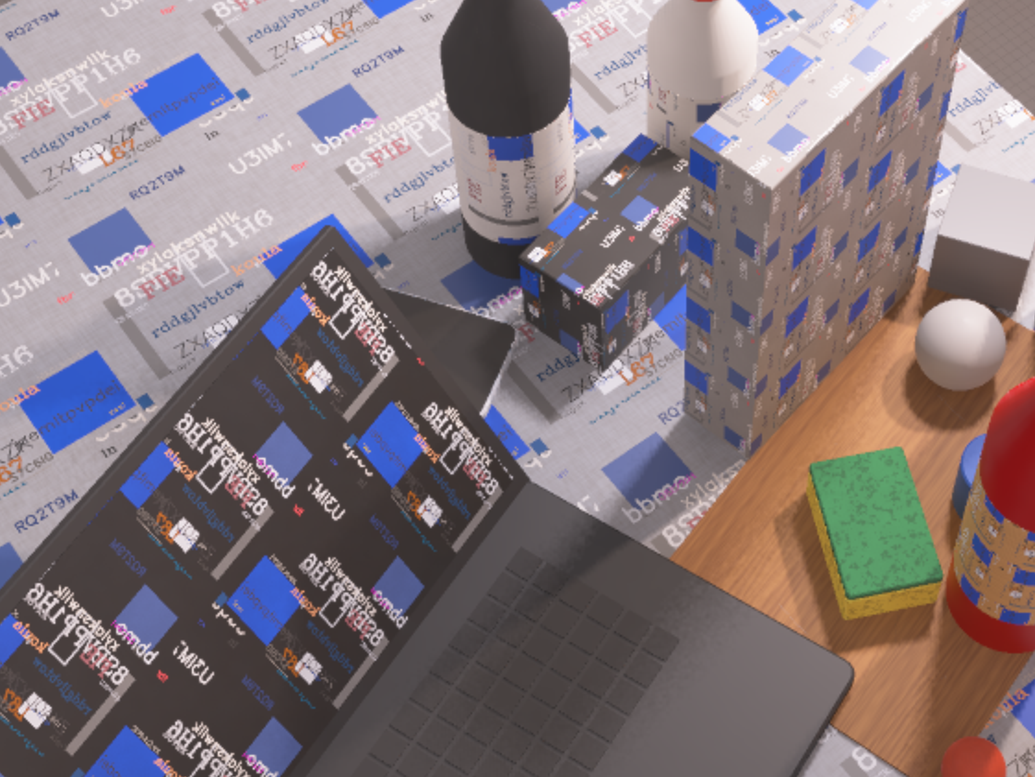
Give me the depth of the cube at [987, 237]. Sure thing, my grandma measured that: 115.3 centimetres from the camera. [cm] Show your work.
Depth ≈ 115.3 cm (as stated)
There's nothing to calculate: the depth is 115.3 cm.
